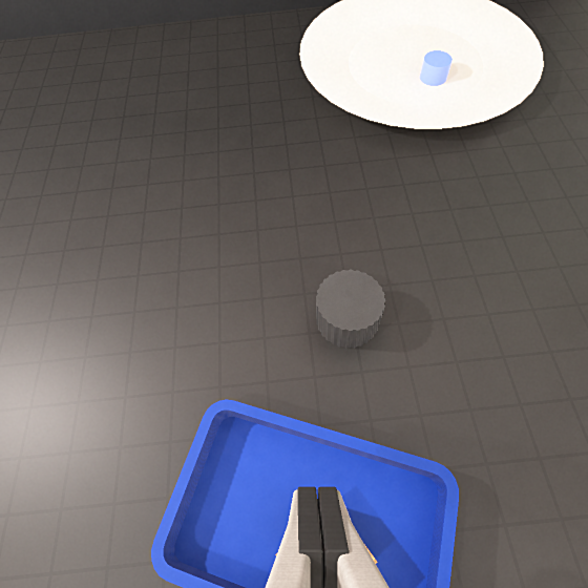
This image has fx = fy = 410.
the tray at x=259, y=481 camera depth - 253 mm.
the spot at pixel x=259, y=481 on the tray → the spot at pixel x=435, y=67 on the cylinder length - 408 mm.
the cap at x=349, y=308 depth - 275 mm.
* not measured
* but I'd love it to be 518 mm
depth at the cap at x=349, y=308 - 275 mm.
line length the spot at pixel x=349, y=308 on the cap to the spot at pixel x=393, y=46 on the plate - 349 mm.
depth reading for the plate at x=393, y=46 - 458 mm.
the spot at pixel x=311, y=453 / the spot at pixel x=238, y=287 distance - 136 mm.
